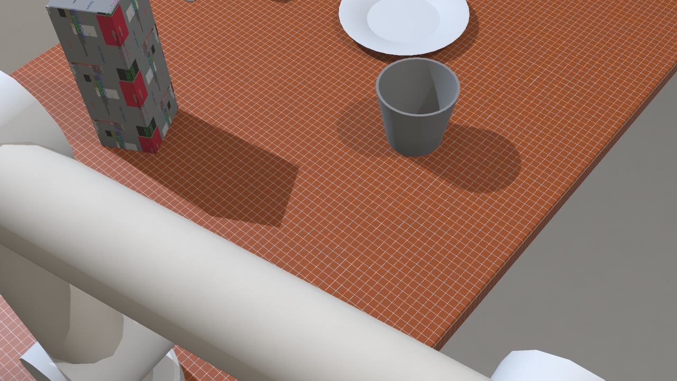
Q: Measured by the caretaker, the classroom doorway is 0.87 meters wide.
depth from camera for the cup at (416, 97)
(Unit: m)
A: approximately 0.866 m
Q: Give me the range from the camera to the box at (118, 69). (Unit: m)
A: approximately 0.765 m
